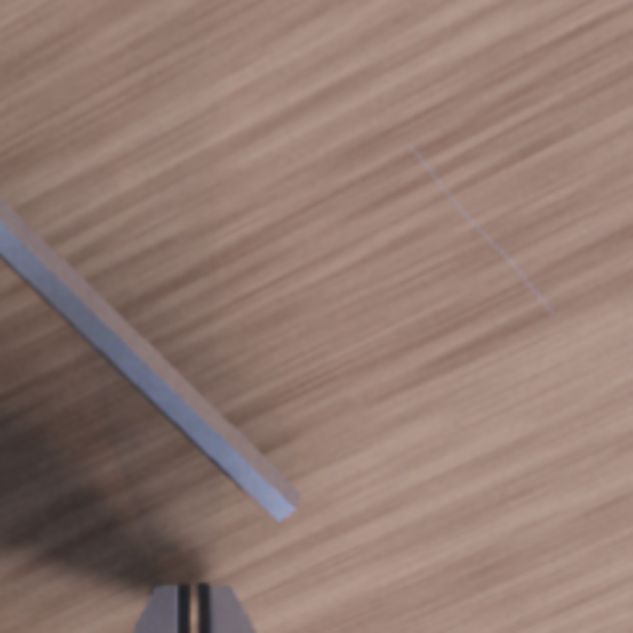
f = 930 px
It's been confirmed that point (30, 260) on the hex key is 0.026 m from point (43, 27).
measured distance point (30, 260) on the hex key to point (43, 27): 0.026 m
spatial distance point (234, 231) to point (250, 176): 0.007 m
